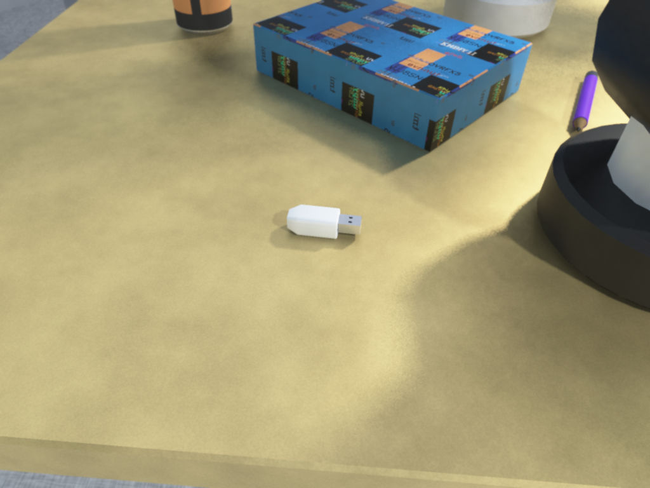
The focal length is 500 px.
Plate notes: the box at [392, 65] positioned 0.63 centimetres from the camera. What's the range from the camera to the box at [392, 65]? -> It looks closer to 33.6 centimetres, so I'd double-check that 0.63 centimetres.
